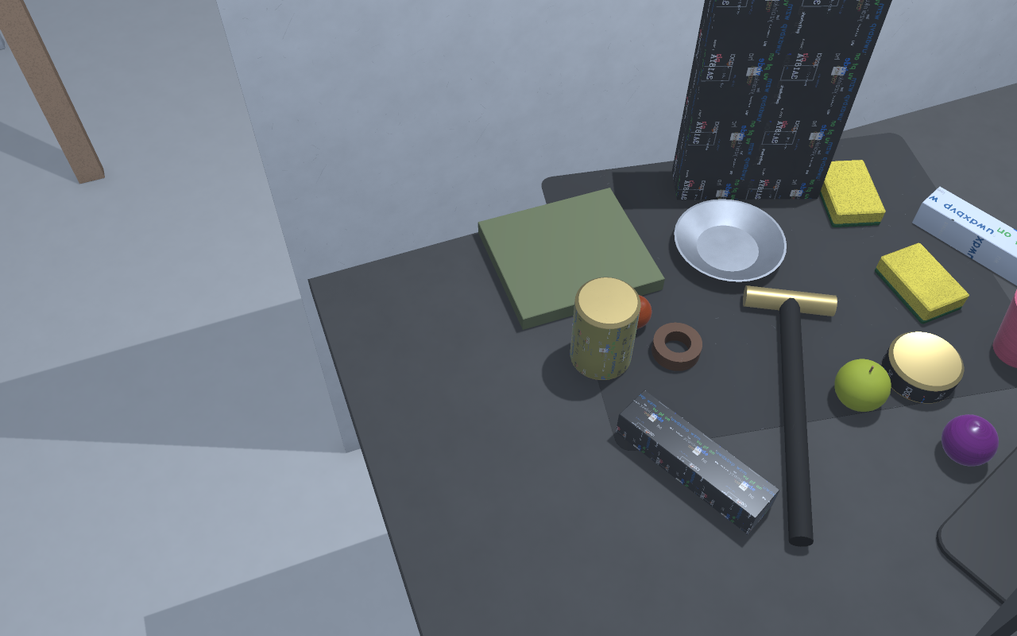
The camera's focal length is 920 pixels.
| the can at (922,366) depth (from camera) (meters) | 1.063 |
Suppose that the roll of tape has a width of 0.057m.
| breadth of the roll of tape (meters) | 0.057 |
